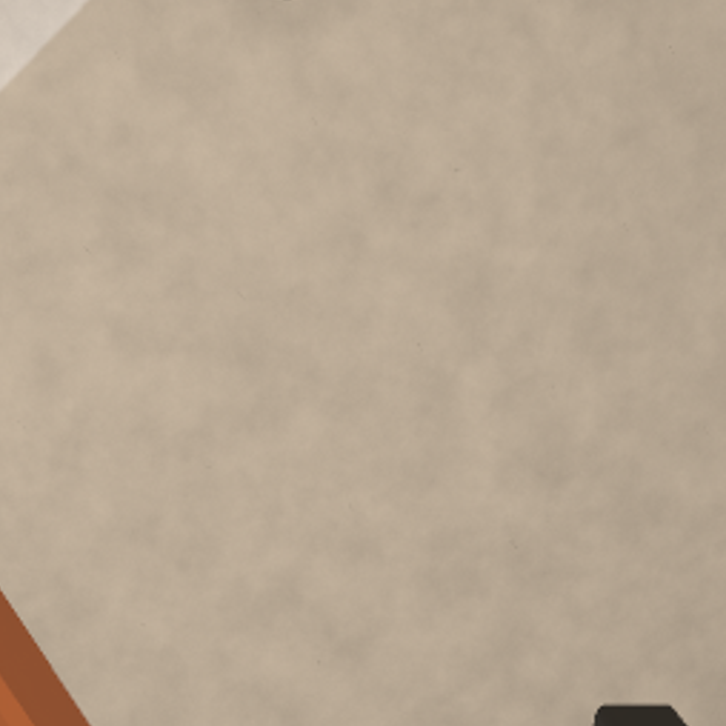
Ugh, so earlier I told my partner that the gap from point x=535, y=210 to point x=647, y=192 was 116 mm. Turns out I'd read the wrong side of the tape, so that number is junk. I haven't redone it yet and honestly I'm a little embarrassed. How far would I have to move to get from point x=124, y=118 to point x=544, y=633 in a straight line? about 750 mm
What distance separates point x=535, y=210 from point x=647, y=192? about 130 mm
